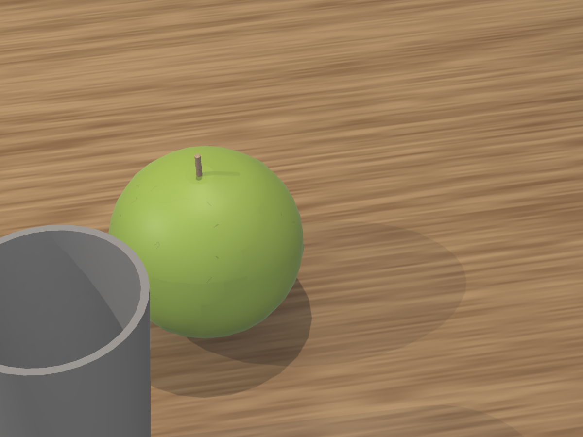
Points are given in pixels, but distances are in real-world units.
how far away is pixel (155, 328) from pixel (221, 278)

about 0.068 m

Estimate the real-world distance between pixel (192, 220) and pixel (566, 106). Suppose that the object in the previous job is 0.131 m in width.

about 0.247 m

